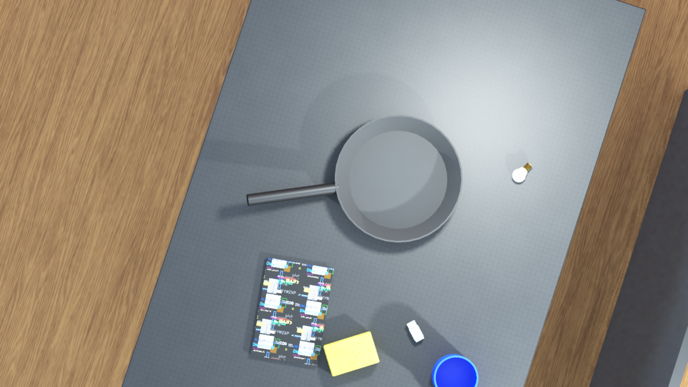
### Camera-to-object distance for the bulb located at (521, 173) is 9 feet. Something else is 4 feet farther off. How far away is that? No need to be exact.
13 feet

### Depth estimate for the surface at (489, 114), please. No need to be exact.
approx. 9 feet

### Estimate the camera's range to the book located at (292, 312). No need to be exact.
approx. 9 feet

